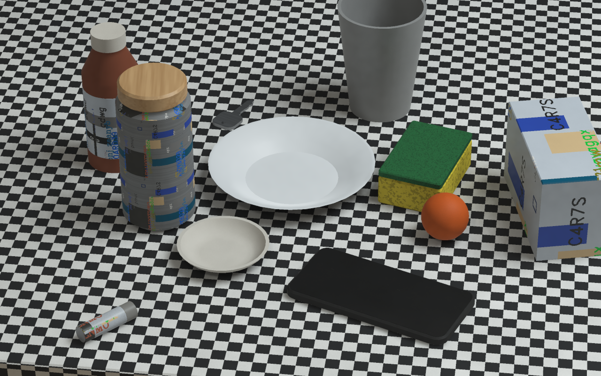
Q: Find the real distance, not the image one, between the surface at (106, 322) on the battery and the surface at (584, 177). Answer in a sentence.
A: They're about 0.4 meters apart.
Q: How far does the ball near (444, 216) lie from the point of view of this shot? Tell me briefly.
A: Looks like 1.6 meters.
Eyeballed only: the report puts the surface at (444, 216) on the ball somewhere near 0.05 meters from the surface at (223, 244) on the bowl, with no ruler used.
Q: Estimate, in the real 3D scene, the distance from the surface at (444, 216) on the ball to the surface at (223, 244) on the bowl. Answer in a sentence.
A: I'd say 0.18 meters.
